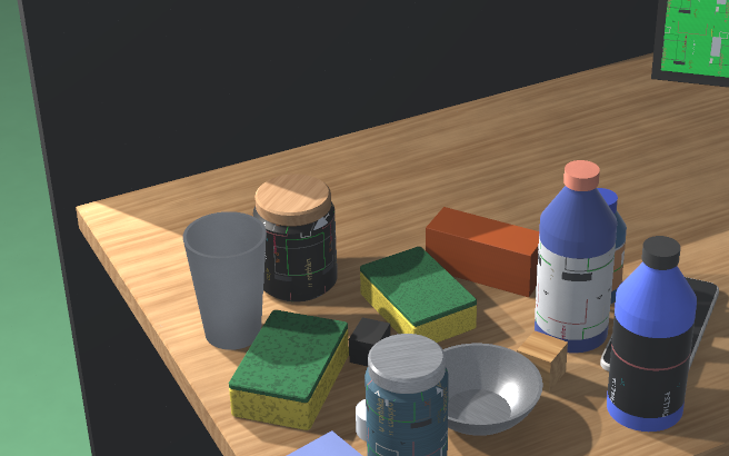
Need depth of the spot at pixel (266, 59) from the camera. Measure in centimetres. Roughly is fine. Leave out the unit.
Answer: 170
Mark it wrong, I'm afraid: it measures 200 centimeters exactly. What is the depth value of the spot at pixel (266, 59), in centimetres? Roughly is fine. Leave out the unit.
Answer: 200
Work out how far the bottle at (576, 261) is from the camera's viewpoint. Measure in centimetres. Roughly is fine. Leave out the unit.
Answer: 158
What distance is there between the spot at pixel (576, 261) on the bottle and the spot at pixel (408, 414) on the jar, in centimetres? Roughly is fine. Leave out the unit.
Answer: 29
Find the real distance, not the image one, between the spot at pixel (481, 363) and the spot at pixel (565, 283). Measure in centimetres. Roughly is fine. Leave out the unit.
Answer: 12
